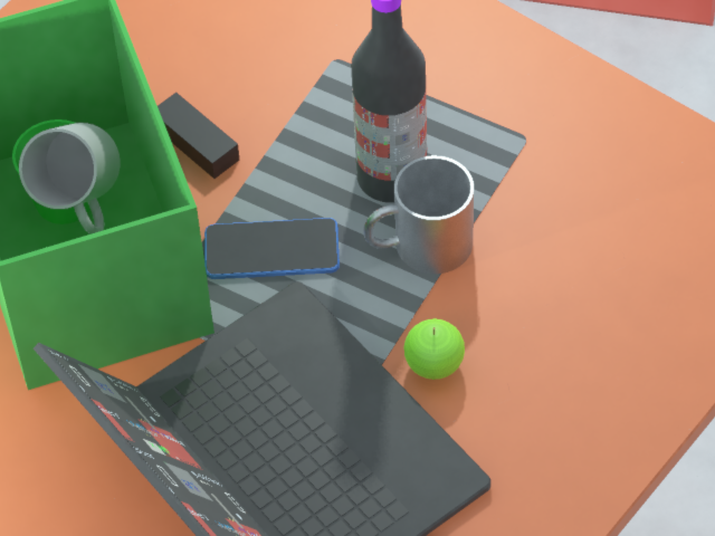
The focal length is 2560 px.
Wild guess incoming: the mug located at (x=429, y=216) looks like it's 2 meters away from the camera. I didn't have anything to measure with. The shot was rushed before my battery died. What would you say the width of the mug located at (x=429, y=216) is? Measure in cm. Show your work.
Depth ~ 265.3 cm
Opposite edges: (394, 192), (473, 236)
Apparent size = sqrt((473 - 394)**2 + (236 - 192)**2) = 90 px
True size = depth * apparent size / focal length = 265.3 * 90 / 2560 = 9.3 cm
